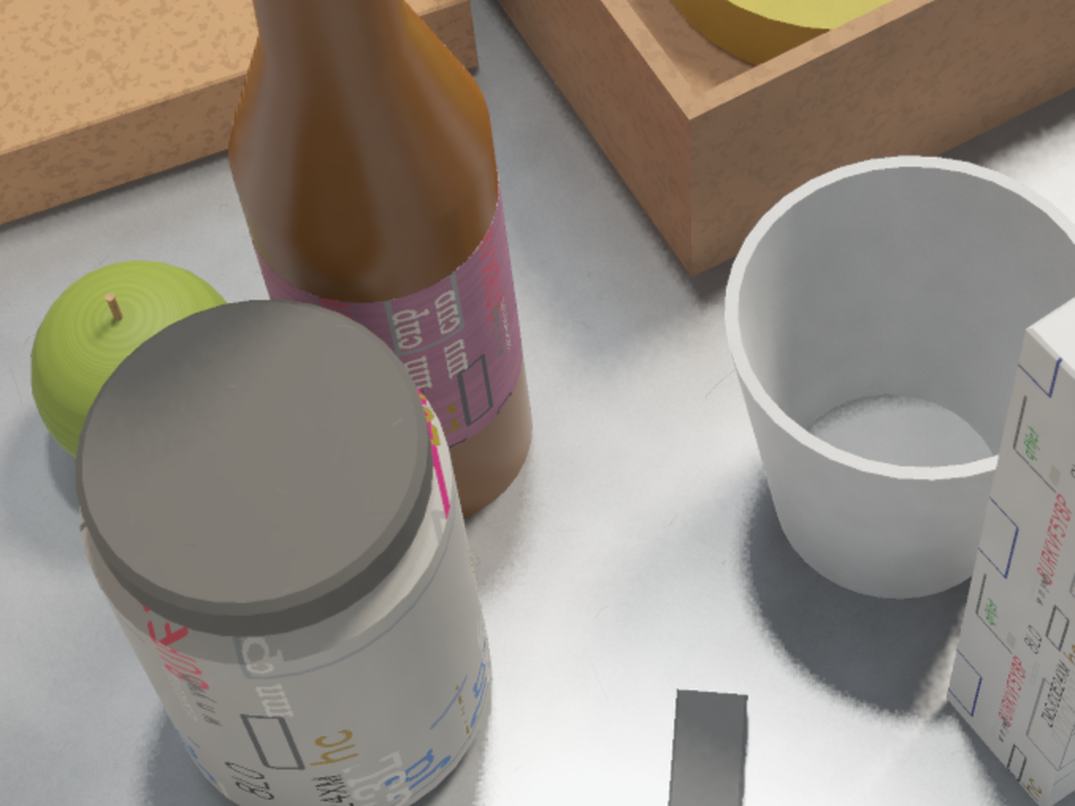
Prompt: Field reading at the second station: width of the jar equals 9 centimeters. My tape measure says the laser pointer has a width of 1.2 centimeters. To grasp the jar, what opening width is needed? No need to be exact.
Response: 9 centimeters.

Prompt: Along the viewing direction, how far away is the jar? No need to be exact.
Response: 55 centimeters.

